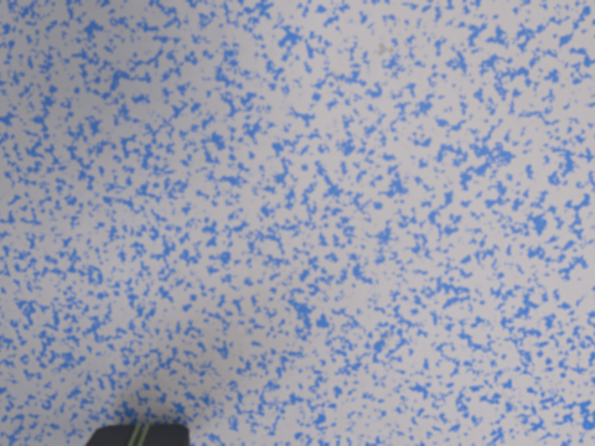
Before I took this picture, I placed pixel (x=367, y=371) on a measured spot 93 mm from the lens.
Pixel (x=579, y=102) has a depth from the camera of 84 mm.
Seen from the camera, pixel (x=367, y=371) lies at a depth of 93 mm.
